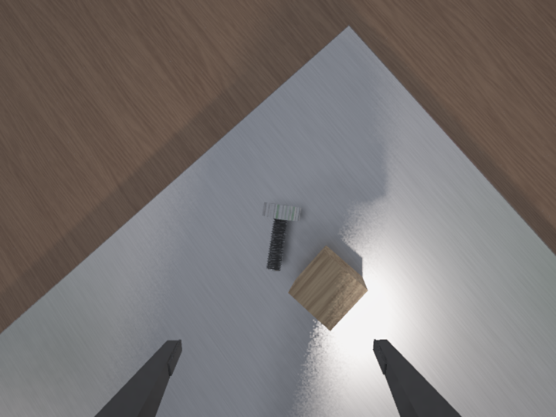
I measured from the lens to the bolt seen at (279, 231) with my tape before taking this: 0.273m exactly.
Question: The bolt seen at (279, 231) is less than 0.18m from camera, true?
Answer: No

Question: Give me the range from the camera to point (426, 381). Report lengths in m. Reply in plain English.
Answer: 0.112m from the camera.

